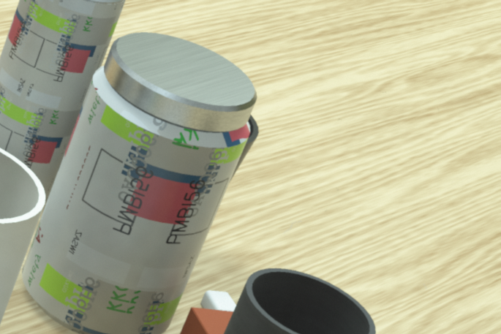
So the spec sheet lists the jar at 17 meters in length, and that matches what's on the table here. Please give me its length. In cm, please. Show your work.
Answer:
17 meters can't be right, so I'll go by the picture.
Depth: about 98.2 cm
Edge pixels: (79, 333), (195, 44)
Span in the image = sqrt((195 - 79)^2 + (333 - 44)^2) = 311 px
Focal length: about 1980 px
Actual span = depth * span in the image / focal length = 98.2 * 311 / 1980 = 15.4 cm
